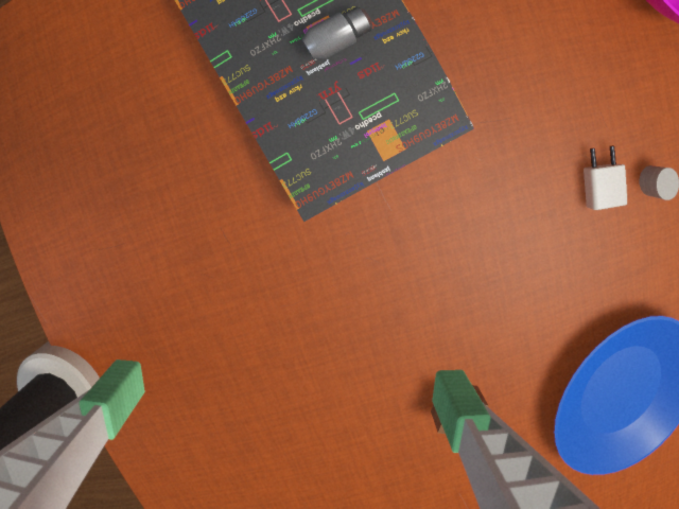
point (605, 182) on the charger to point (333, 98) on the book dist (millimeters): 211
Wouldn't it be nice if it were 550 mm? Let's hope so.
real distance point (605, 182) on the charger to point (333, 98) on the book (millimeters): 211
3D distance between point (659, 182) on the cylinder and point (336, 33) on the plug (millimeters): 267
